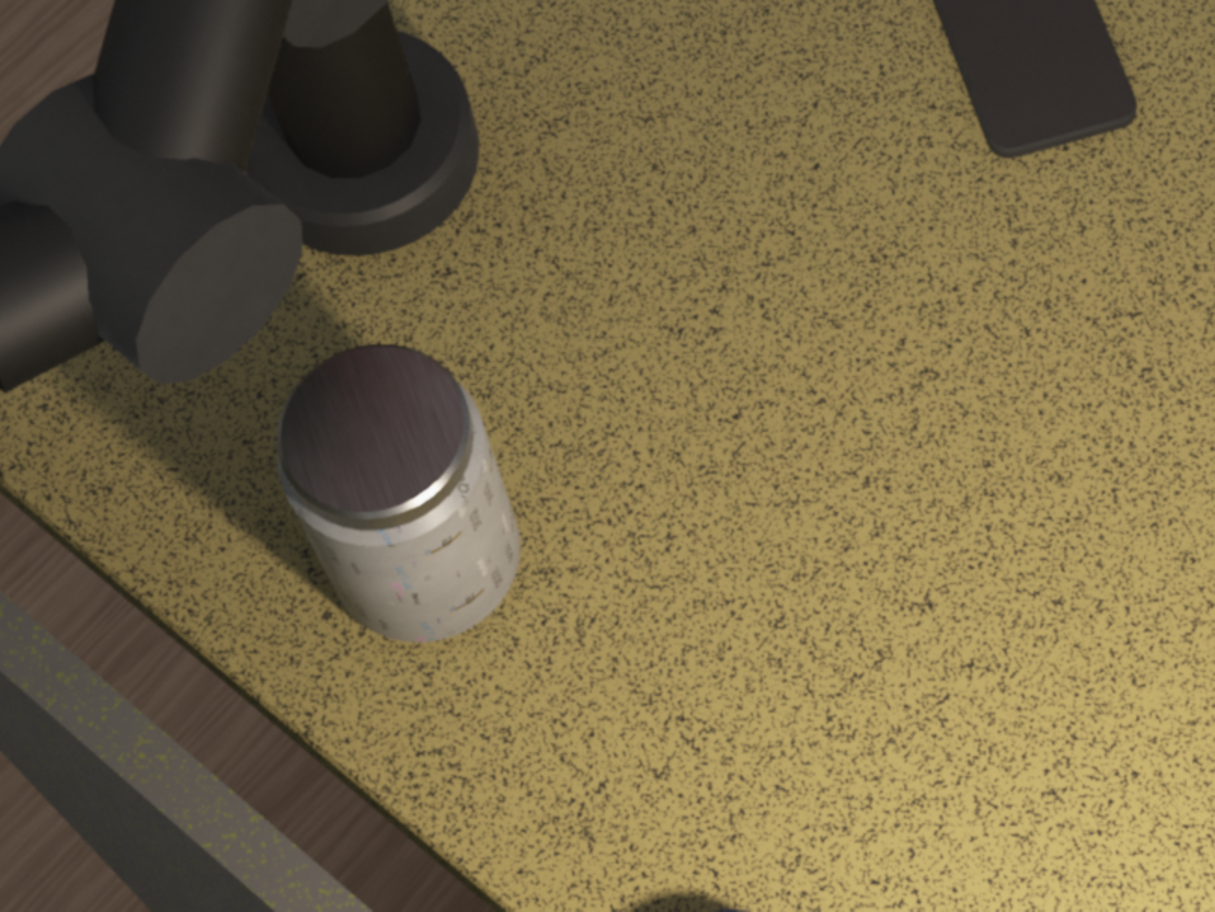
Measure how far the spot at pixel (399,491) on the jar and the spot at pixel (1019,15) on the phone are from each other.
15.6 in
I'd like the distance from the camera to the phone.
49.6 in
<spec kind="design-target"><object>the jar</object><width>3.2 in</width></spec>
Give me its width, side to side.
3 in
